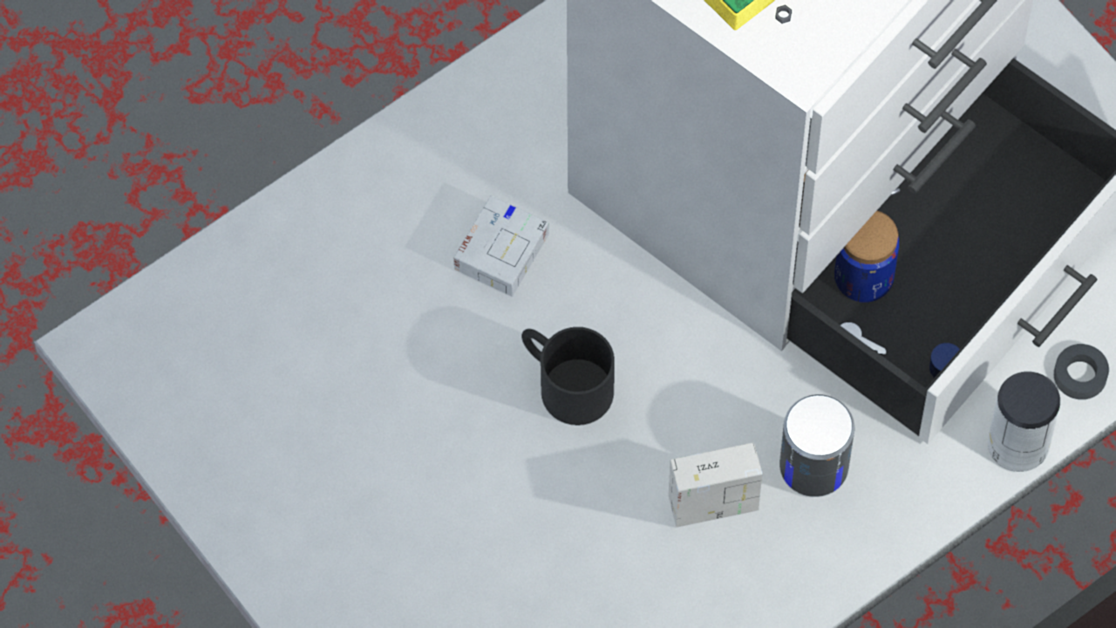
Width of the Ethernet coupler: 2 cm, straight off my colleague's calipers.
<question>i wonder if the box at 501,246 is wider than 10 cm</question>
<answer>No</answer>
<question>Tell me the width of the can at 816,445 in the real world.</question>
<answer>7 cm</answer>
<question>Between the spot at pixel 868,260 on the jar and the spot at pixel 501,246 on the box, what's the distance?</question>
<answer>40 cm</answer>
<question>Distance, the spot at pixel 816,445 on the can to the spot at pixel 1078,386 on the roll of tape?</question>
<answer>32 cm</answer>
